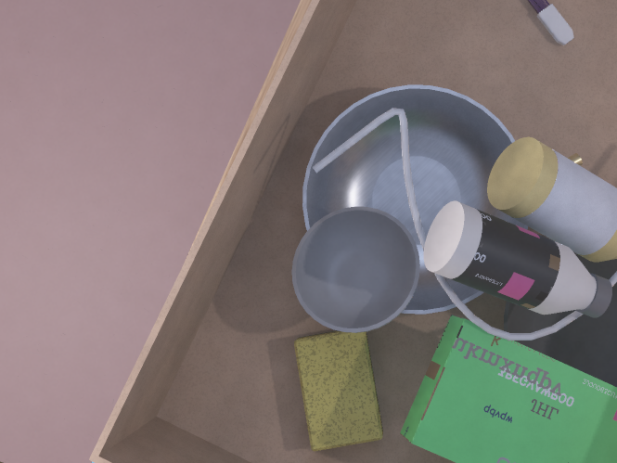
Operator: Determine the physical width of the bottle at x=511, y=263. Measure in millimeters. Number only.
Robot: 51
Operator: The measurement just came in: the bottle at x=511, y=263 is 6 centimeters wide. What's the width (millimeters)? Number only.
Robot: 60
